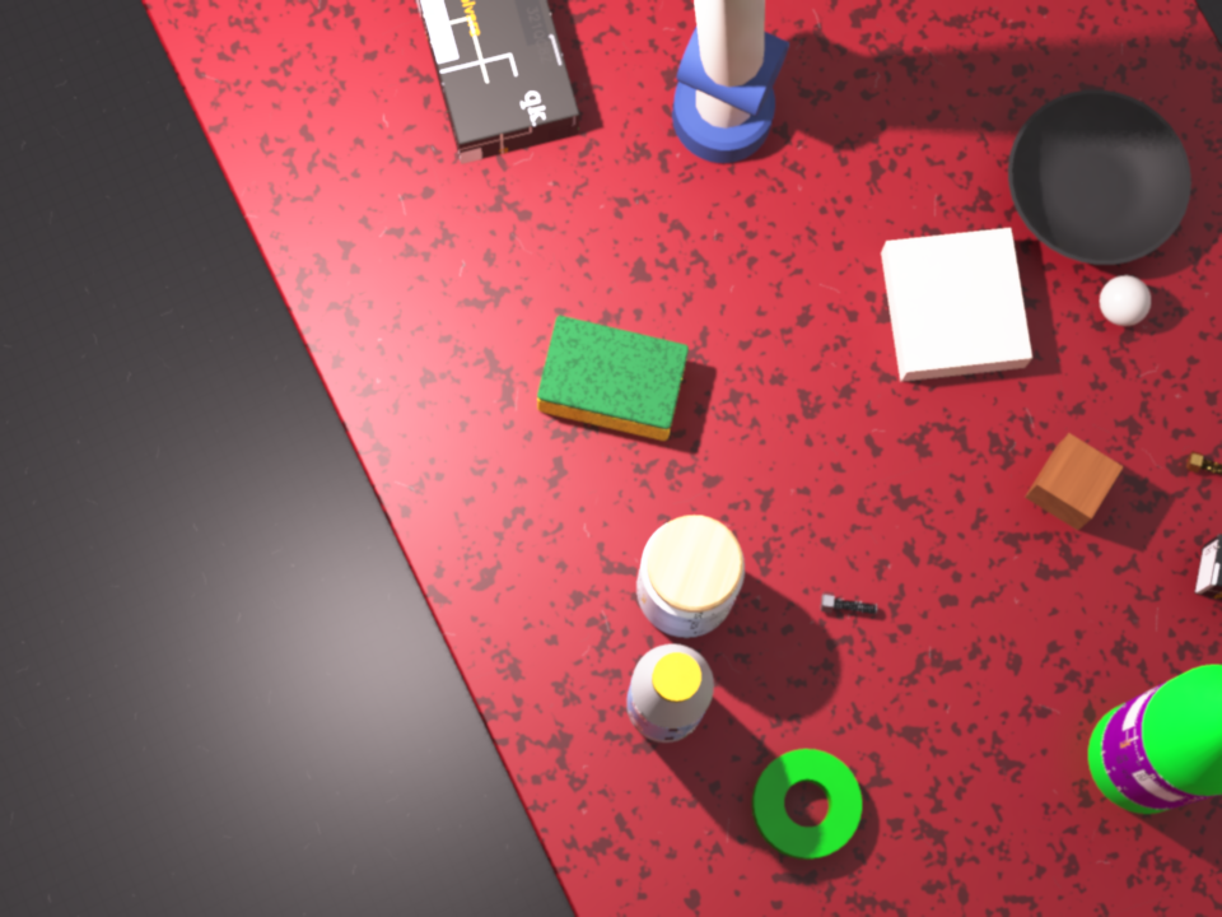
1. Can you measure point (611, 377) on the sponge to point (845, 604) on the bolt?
roughly 0.22 m
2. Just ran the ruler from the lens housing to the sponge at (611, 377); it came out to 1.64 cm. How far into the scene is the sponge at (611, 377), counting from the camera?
About 1.64 m, going by the photo. Is 1.64 cm a typo?
